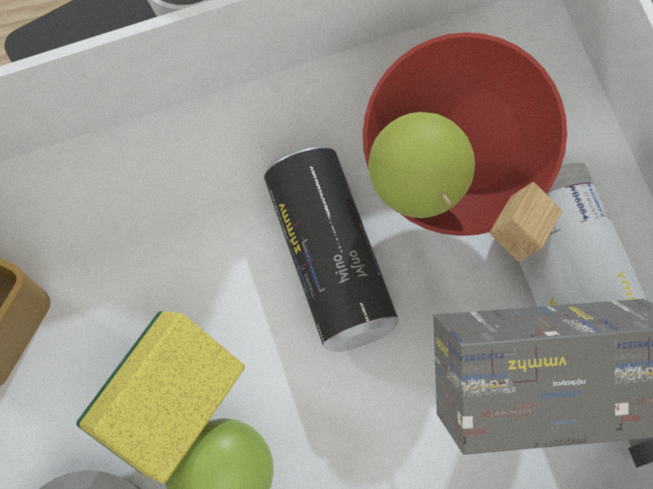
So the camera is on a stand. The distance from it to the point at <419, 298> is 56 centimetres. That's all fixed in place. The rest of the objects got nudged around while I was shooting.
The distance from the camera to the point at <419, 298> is 56 centimetres.
